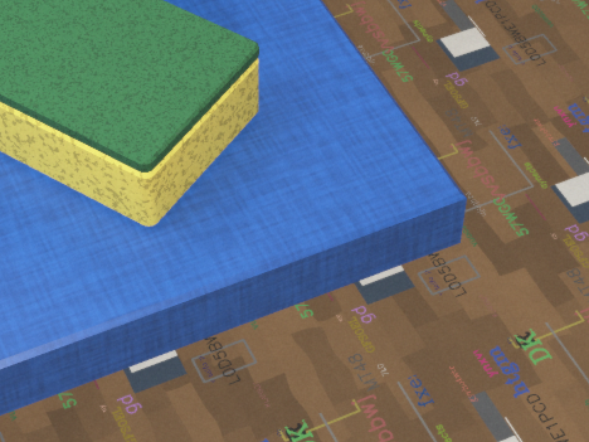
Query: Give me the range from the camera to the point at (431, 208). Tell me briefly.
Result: About 0.565 metres.
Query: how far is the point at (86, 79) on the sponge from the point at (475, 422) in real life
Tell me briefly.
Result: Straight line: 0.75 metres.
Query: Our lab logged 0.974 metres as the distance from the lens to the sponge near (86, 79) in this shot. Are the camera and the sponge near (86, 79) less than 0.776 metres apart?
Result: no
